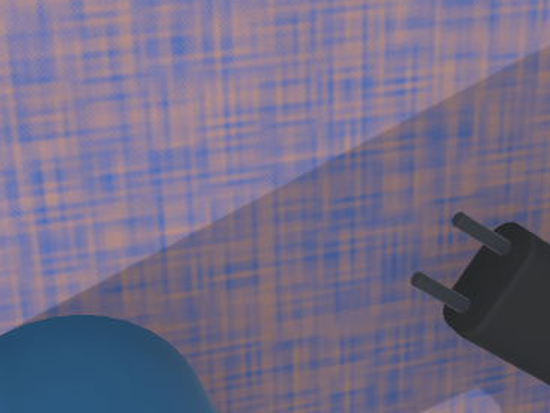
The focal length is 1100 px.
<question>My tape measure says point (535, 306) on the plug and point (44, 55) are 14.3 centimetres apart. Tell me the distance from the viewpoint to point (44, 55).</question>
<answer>25.1 centimetres.</answer>
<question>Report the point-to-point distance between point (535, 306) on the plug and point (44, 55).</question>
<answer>14.3 centimetres.</answer>
